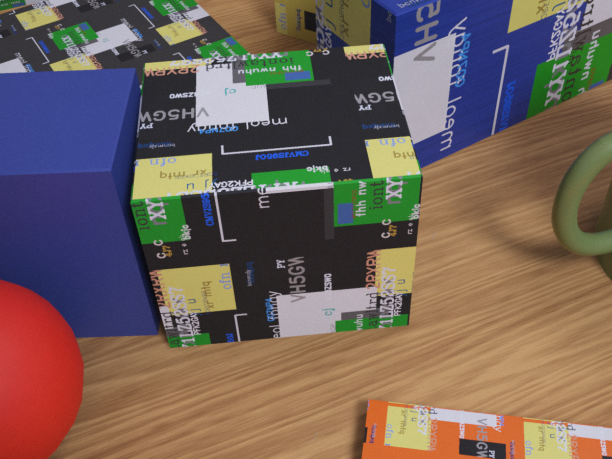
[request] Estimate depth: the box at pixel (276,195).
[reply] 275mm.
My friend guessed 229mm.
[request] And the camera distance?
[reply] 275mm.
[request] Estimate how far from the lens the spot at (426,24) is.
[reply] 344mm.
